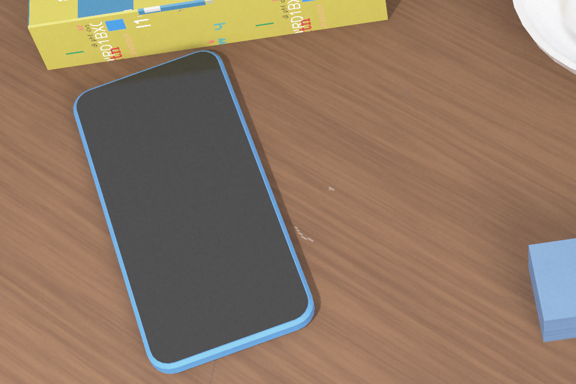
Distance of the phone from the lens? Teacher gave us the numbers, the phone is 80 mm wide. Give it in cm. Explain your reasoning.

Actual span ~ 8.0 cm (from the question)
Opposite edges: (112, 238), (268, 182)
Span in the image = sqrt((268 - 112)**2 + (238 - 182)**2) = 166 px
Focal length ~ 1480 px
Distance from the camera = focal length * actual span / span in the image = 1480 * 8.0 / 166 = 71.3 cm
